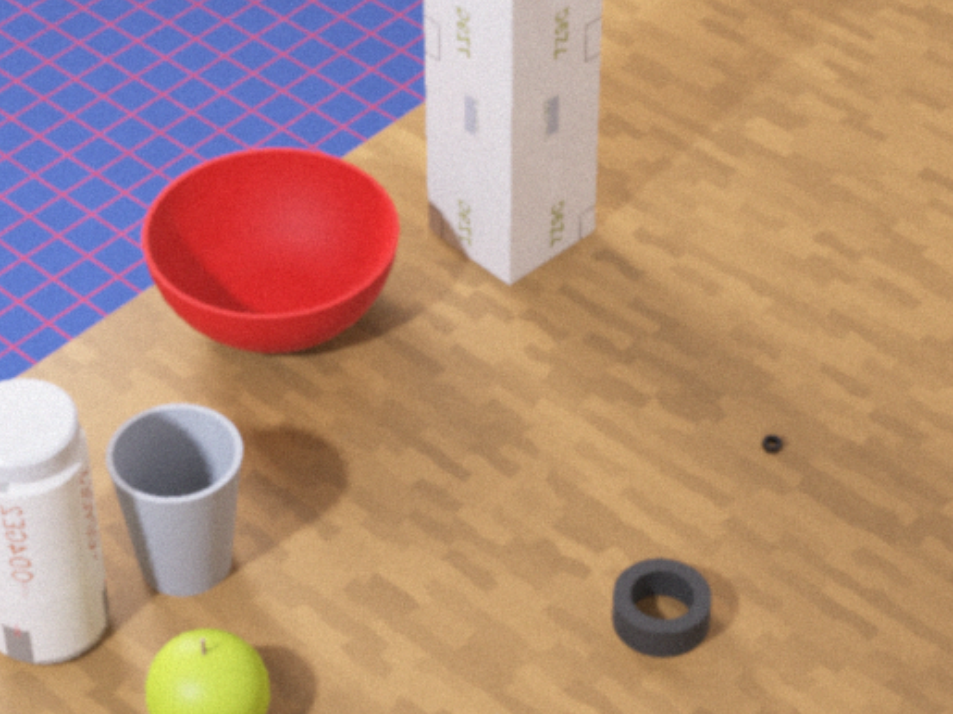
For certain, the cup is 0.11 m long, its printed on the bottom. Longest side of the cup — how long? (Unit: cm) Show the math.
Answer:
Physical span ≈ 11.0 cm (your figure)
There's nothing to calculate: the length is 11.0 cm.
